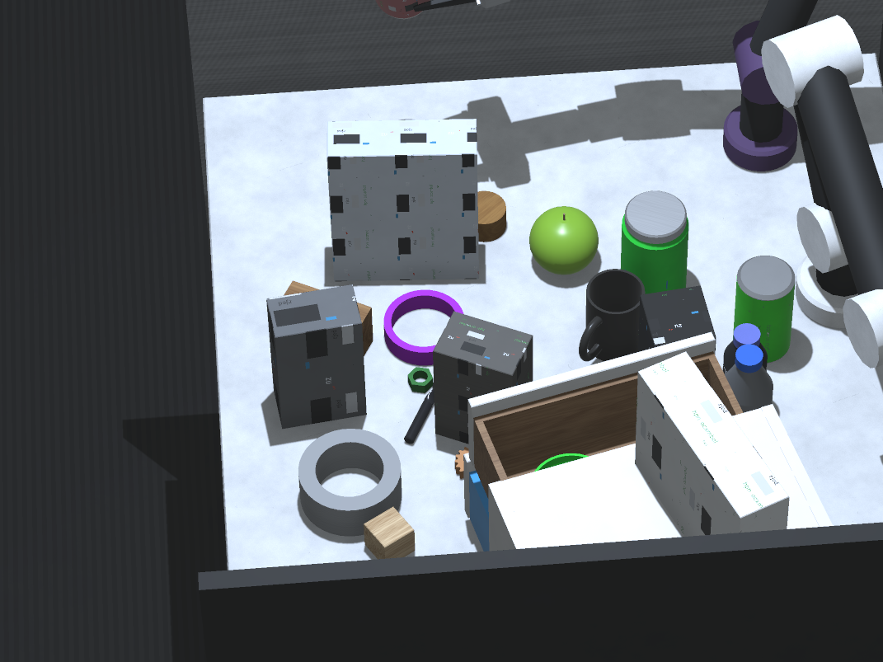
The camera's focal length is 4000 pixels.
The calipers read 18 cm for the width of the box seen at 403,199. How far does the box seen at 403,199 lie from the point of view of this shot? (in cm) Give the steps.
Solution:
Physical size ~ 18.0 cm (as stated)
Opposite edges: (330, 201), (477, 198)
Size in the image = sqrt((477 - 330)**2 + (201 - 198)**2) = 147 px
Depth = focal length * physical size / size in the image = 4000 * 18.0 / 147 = 489.8 cm
